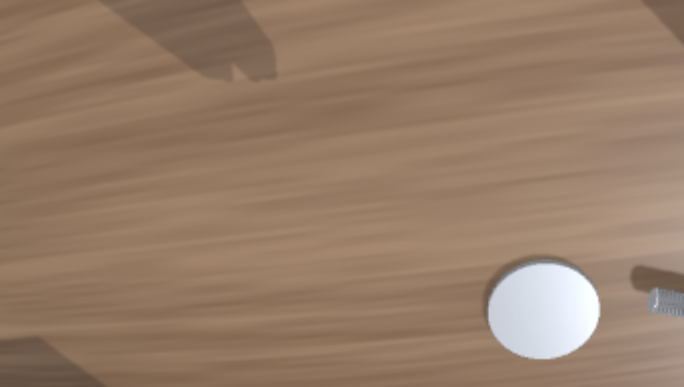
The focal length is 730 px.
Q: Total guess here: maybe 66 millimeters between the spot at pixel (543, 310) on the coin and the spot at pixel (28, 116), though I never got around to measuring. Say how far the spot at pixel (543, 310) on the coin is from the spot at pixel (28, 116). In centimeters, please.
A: approximately 13.1 cm
